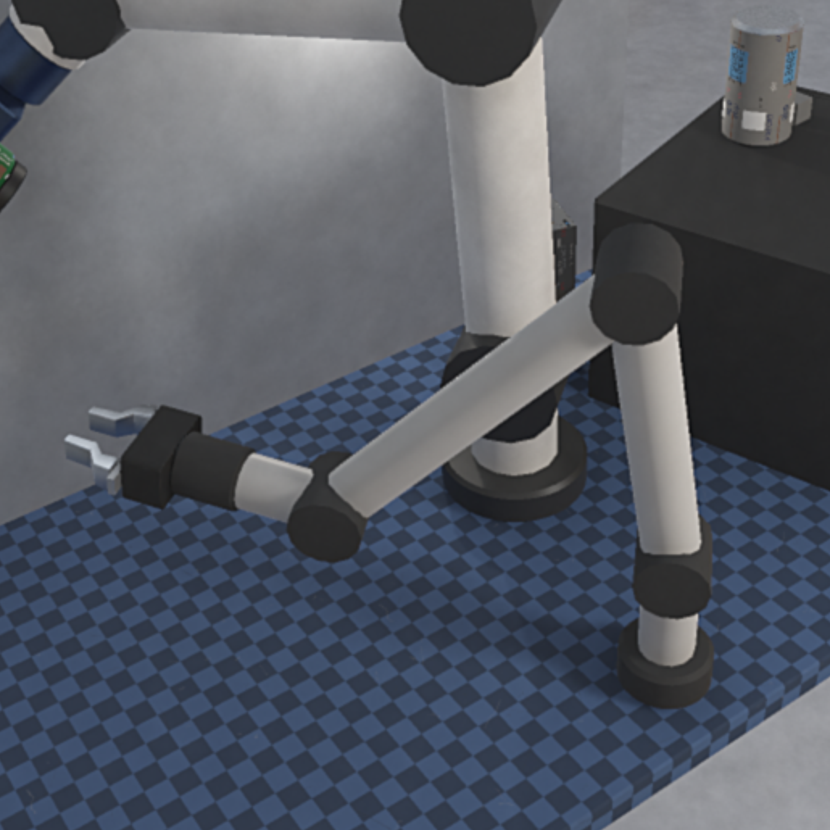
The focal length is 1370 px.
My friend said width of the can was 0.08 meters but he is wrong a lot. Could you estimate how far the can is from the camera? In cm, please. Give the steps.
True span ~ 6.5 cm
Edges: (727, 72), (797, 80)
Span in pixels = sqrt((797 - 727)**2 + (80 - 72)**2) = 70 px
Depth = focal length * true span / span in pixels = 1370 * 6.5 / 70 = 127.2 cm
